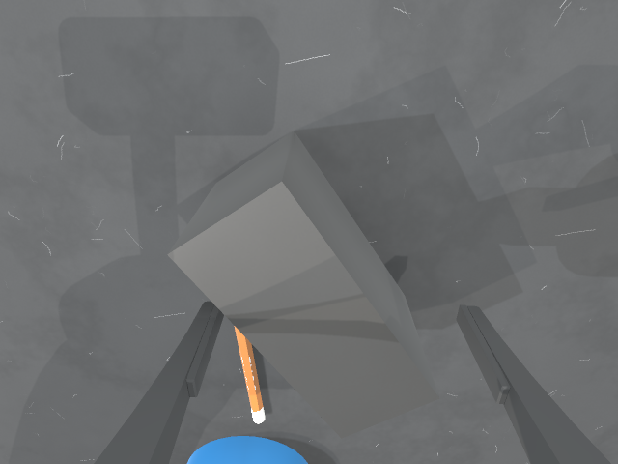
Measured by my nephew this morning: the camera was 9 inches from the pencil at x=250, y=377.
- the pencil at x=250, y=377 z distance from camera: 9 inches
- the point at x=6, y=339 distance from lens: 9 inches
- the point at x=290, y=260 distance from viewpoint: 5 inches
